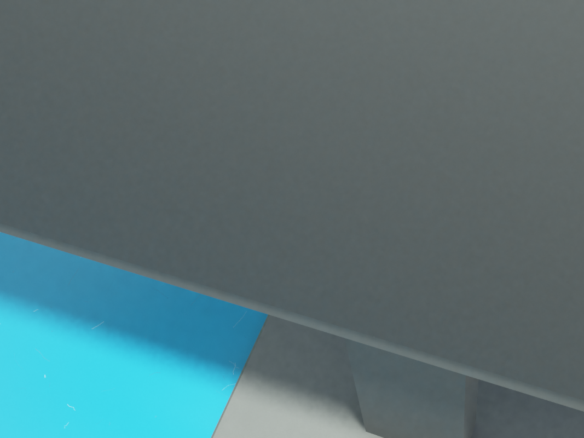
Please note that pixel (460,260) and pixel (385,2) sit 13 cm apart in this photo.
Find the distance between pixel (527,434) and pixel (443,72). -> 39.2 cm
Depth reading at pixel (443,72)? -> 25.4 cm
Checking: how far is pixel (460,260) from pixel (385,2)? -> 13 cm
